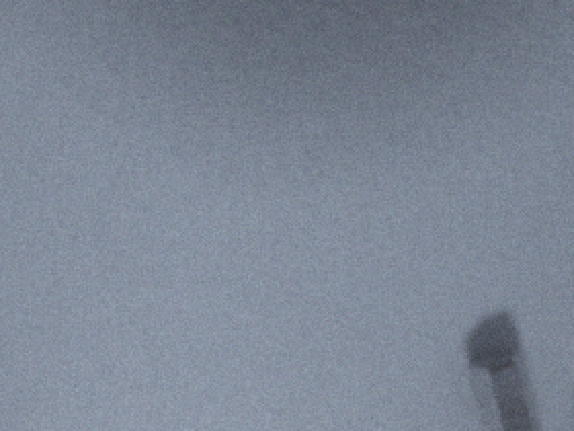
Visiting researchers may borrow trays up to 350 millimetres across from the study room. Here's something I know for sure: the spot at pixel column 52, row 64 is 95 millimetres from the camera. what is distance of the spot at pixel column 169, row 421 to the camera Around 106 millimetres.
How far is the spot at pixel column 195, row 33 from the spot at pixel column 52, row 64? Around 21 millimetres.
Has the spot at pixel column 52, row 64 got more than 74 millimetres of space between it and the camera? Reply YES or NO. YES.
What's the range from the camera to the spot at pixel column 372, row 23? Around 100 millimetres.
